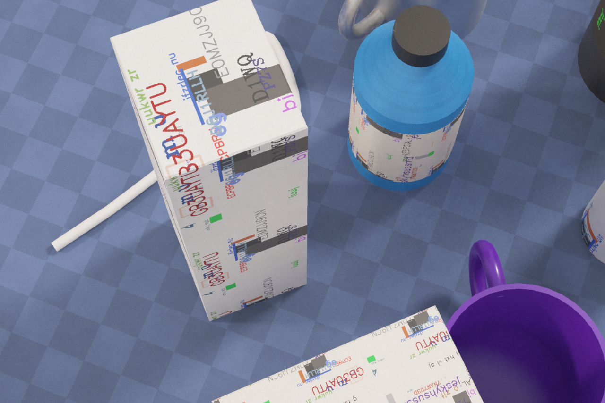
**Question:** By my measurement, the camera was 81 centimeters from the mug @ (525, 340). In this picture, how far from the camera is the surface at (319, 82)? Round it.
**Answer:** 89 centimeters

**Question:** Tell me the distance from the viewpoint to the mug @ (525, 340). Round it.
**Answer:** 81 centimeters

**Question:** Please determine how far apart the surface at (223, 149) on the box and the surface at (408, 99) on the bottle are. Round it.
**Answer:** 21 centimeters

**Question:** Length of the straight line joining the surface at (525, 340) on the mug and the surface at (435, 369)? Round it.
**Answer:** 24 centimeters

